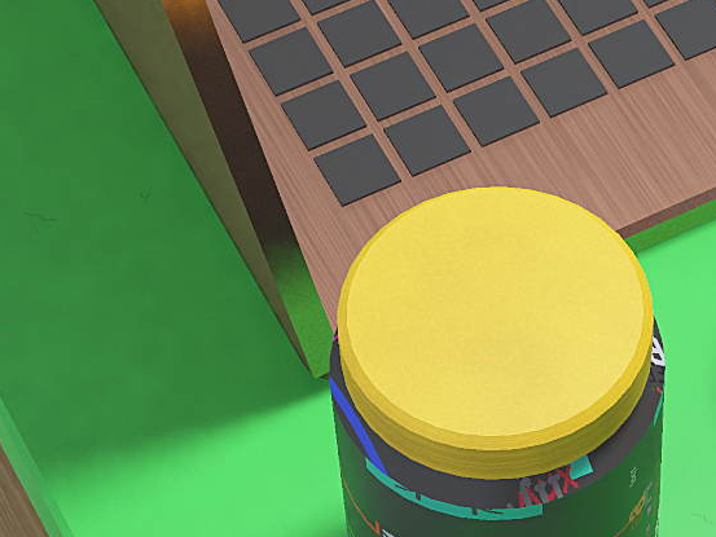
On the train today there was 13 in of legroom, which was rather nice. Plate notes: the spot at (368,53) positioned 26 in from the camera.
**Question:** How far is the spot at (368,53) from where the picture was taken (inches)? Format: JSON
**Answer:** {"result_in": 26}

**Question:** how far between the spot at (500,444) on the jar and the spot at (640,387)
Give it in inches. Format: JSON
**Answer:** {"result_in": 1}

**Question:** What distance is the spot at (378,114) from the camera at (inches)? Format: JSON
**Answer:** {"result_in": 26}

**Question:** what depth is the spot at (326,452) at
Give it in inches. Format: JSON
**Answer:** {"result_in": 24}

